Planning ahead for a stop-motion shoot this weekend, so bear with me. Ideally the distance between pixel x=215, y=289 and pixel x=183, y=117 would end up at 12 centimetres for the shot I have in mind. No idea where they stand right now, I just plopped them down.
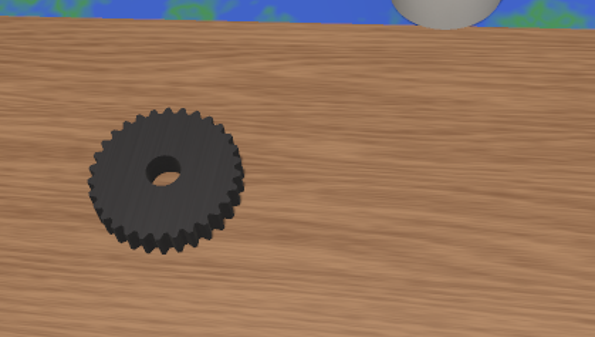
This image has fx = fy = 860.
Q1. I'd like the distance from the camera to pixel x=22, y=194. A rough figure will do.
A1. Looks like 33 centimetres.

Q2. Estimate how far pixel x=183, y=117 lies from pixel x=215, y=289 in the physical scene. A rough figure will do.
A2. My estimate is 7 centimetres.

